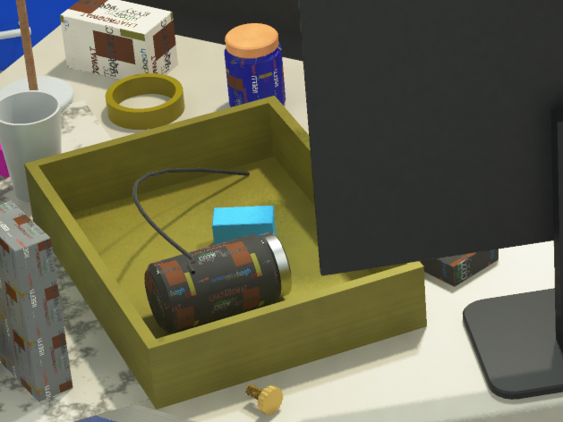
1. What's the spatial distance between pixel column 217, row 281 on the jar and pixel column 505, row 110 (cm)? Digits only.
38
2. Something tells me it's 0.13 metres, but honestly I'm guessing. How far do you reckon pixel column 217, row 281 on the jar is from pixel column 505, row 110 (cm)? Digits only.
38
